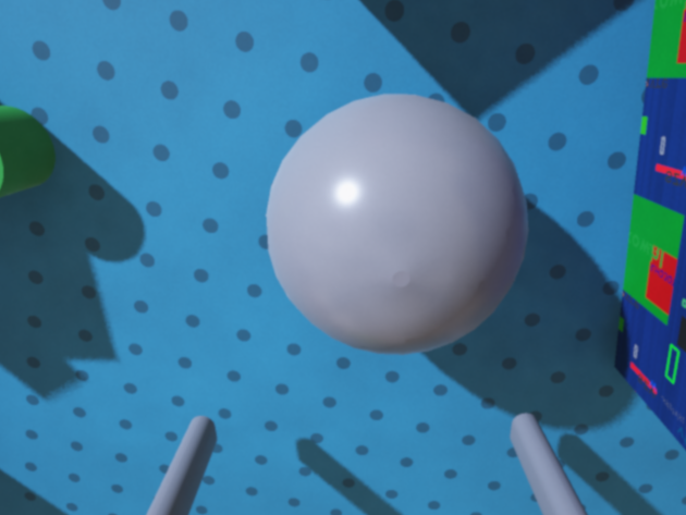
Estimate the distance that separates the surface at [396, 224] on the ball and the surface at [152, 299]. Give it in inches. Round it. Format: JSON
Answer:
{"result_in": 4}
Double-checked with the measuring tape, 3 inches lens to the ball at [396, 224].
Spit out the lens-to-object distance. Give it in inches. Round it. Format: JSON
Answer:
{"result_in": 3}
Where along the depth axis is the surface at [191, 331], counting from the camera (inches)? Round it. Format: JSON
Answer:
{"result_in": 6}
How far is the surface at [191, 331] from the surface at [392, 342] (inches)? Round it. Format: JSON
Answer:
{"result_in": 4}
